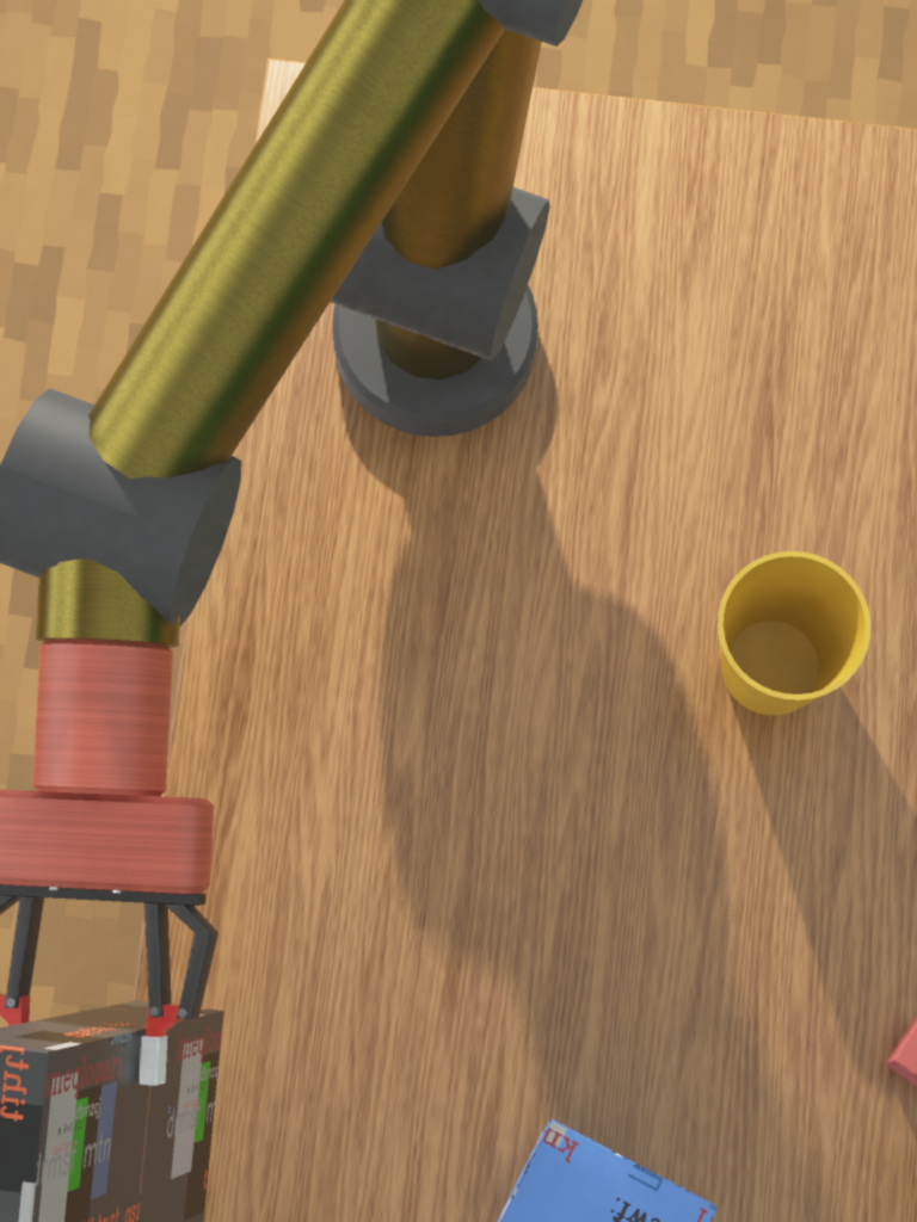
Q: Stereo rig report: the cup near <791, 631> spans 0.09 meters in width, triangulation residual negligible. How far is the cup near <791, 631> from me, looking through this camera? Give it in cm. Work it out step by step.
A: True size ≈ 9.0 cm (as stated)
Edge pixels: (721, 662), (861, 592)
Size in pixels = √((861 - 721)² + (662 - 592)²) = 157 px
Focal length ≈ 2650 px
Depth = focal length × true size / size in pixels = 2650 × 9.0 / 157 = 151.9 cm
